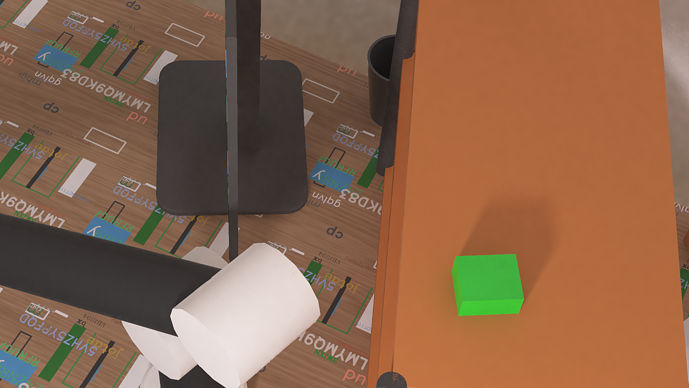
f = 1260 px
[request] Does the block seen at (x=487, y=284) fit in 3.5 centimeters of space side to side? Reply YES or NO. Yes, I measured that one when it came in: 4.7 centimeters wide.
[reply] NO
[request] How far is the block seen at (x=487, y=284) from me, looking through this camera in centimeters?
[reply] 88.3 centimeters
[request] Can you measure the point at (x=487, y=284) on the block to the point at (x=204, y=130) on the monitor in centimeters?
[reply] 63.9 centimeters
